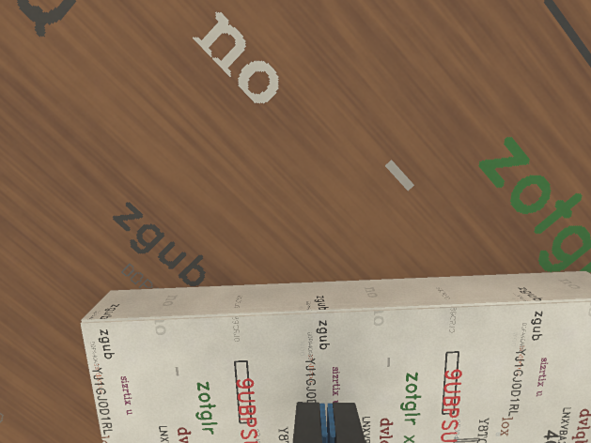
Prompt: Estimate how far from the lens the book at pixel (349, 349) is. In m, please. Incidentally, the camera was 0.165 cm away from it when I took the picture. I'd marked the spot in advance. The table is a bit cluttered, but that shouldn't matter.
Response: 0.165 cm can't be right. It looks like about 0.165 m.

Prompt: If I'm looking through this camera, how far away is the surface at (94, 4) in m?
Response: Roughly 0.156 m.

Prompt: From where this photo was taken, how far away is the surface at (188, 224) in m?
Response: The depth is 0.179 m.

